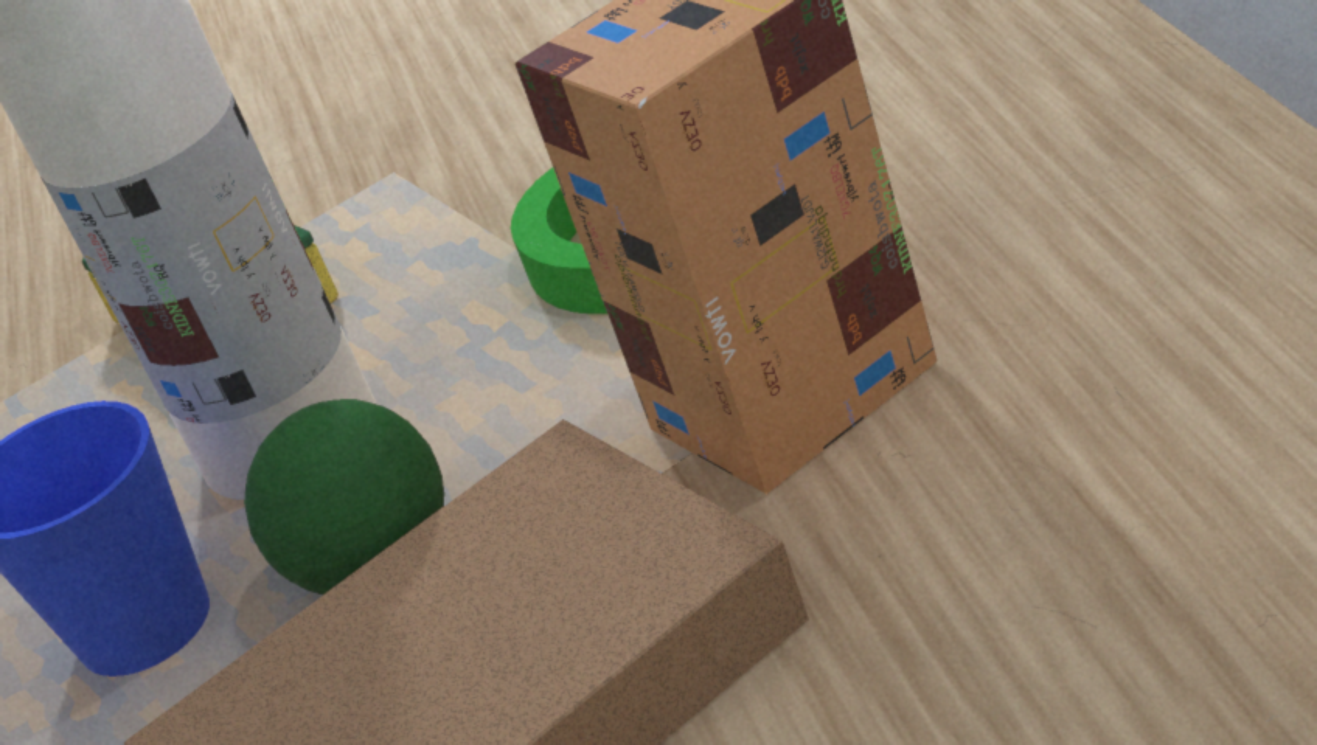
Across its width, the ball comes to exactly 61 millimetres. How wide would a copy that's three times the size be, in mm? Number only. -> 183
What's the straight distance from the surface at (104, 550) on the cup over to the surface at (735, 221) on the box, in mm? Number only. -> 221
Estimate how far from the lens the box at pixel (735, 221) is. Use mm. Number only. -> 608
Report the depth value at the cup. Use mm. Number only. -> 640
